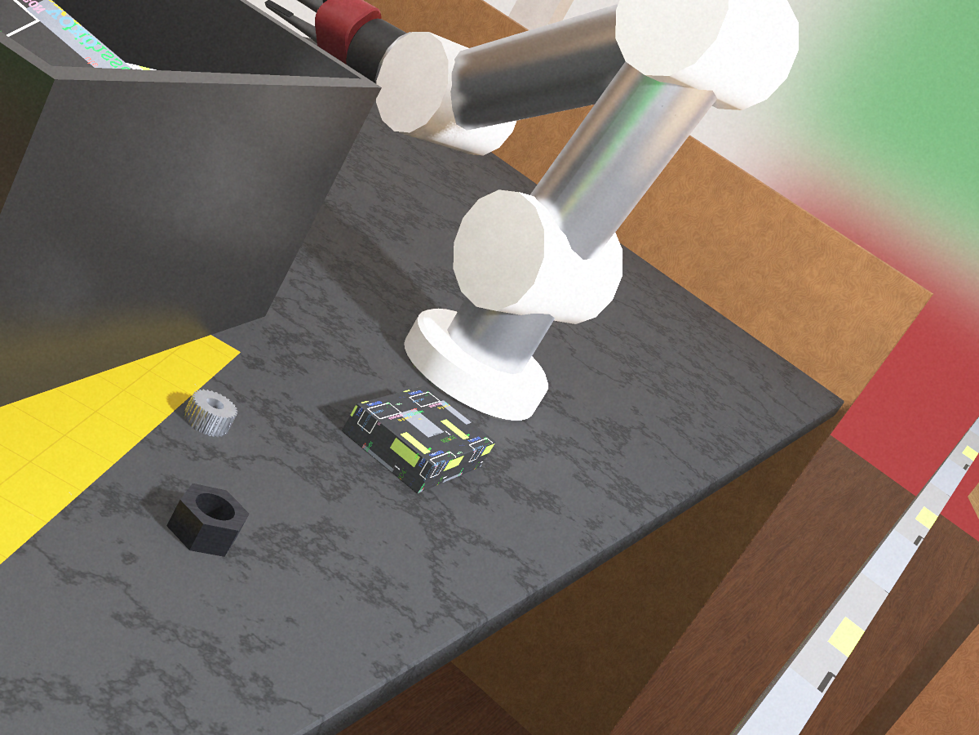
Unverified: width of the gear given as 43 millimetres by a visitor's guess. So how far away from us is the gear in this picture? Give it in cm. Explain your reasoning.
Real span ~ 3.2 cm
Endpoints: (188, 402), (231, 423)
Span in pixels = sqrt((231 - 188)**2 + (423 - 402)**2) = 48 px
Focal length ~ 1210 px
Distance from the camera = focal length * real span / span in pixels = 1210 * 3.2 / 48 = 80.7 cm
